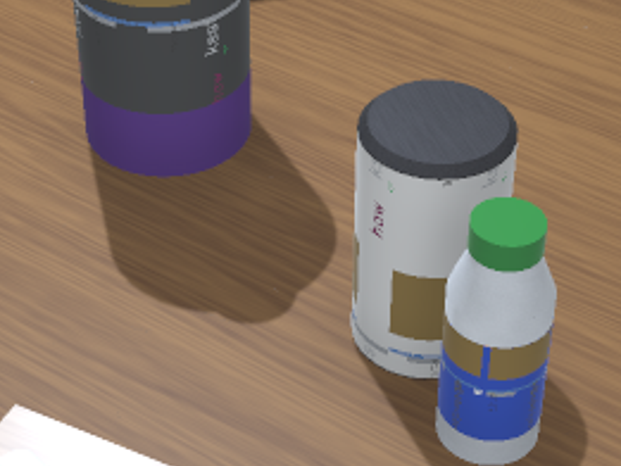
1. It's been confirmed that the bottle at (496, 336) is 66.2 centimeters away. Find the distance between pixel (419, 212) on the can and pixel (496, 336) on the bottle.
It comes to 5.9 centimeters.
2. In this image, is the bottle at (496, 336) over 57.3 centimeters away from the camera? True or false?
true
